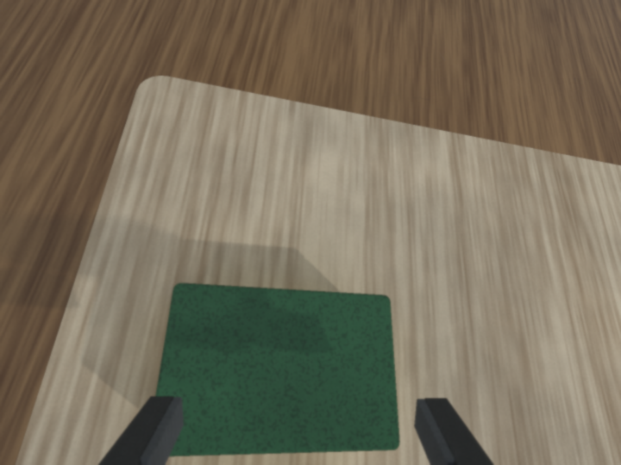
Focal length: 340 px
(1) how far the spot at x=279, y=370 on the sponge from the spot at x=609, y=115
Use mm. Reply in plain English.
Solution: They're about 337 millimetres apart.
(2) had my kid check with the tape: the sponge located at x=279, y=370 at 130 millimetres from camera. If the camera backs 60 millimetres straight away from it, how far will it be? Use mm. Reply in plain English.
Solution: That would be 190 millimetres.
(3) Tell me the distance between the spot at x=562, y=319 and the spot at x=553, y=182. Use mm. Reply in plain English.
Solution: 101 millimetres
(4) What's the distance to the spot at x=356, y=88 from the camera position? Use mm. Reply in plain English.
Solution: That's 244 millimetres.
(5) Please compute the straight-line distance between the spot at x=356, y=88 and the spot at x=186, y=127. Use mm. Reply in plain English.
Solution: 121 millimetres
